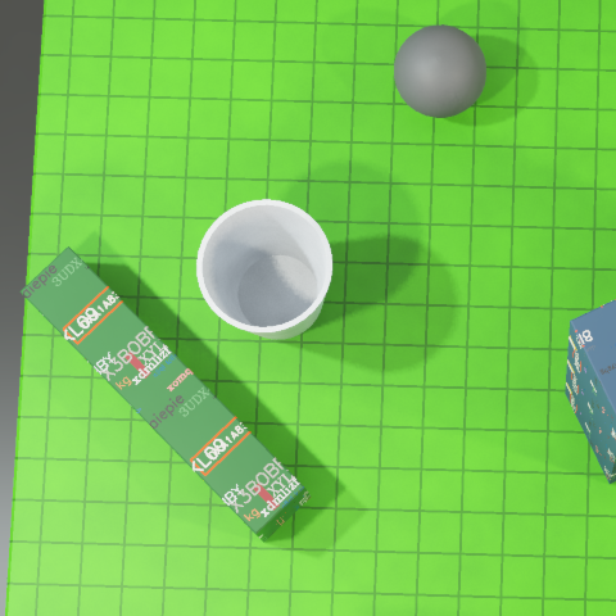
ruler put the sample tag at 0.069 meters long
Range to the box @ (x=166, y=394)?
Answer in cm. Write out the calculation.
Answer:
Actual size ≈ 19.7 cm
Opposite edges: (44, 269), (288, 519)
Apparent size = √((288 − 44)² + (519 − 269)²) = 349 px
Focal length ≈ 2750 px
Depth = focal length × actual size ÷ apparent size = 2750 × 19.7 ÷ 349 = 155.2 cm
